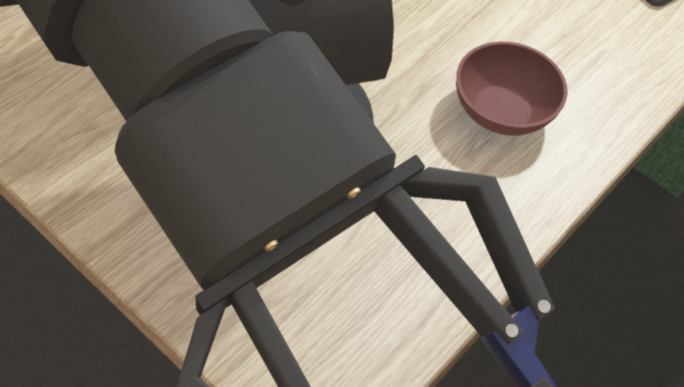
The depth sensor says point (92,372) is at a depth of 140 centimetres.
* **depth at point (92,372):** 140 centimetres
